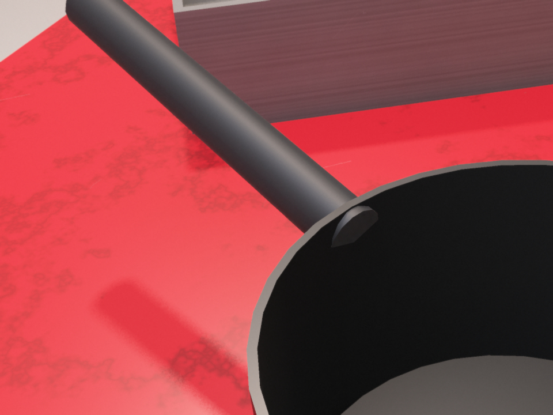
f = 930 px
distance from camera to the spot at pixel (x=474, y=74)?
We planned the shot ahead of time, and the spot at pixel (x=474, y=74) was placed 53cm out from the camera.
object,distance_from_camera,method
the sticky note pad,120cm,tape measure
53cm.
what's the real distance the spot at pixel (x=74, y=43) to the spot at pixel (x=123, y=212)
20.2cm.
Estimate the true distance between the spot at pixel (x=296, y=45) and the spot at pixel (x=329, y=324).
22cm.
